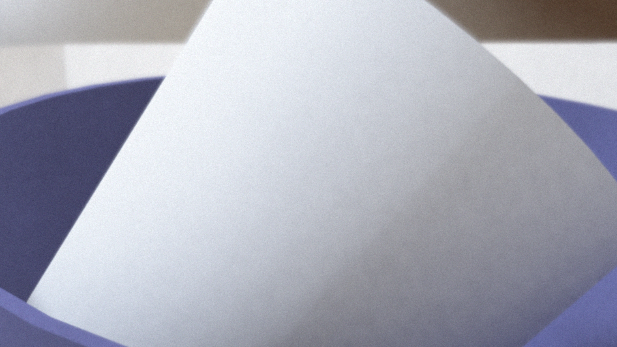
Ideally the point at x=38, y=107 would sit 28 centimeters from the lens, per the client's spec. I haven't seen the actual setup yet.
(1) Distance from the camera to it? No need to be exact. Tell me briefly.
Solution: Its depth is about 23 centimeters.
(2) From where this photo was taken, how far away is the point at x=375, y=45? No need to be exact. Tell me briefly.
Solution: Roughly 14 centimeters from the viewpoint.
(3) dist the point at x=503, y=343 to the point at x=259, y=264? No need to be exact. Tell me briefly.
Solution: That's roughly 4 centimeters.
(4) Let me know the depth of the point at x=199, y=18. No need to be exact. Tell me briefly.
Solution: 363 centimeters from the camera.
